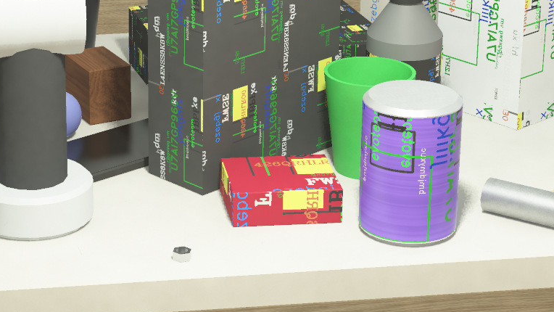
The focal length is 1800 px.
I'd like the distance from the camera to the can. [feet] The camera depth at the can is 4.4 ft.
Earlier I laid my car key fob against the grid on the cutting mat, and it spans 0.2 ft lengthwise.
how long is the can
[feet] The true length of the can, not its pixel size, is 0.4 ft.
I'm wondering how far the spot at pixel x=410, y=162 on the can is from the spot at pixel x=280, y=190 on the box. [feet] The straight-line distance between the spot at pixel x=280, y=190 on the box and the spot at pixel x=410, y=162 on the can is 0.4 ft.
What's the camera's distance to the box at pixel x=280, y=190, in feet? The range from the camera to the box at pixel x=280, y=190 is 4.6 ft.
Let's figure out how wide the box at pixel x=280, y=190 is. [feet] Edge to edge, the box at pixel x=280, y=190 spans 0.3 ft.
